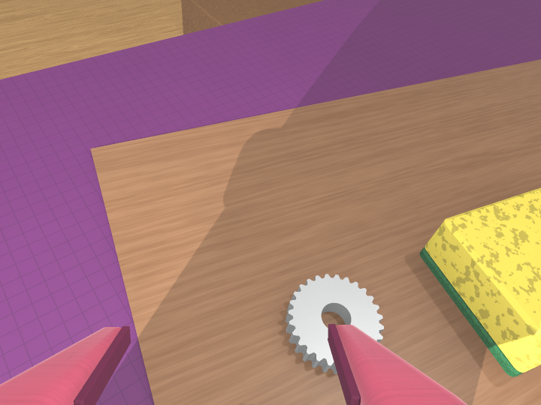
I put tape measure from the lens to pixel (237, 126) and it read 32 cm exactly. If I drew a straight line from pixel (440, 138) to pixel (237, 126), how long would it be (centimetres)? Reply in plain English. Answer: It comes to 17.6 cm.
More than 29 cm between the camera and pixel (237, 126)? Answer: Yes.
